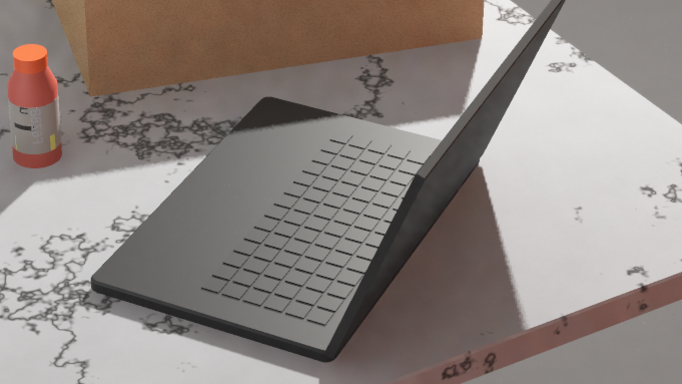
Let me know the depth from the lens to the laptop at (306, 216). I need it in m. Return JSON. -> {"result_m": 1.68}
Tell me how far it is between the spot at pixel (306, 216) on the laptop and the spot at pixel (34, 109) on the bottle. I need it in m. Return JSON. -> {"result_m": 0.26}
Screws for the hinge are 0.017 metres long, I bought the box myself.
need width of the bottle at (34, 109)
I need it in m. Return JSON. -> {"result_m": 0.04}
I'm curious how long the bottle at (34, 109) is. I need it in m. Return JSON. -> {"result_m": 0.11}
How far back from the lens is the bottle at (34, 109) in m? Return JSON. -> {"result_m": 1.74}
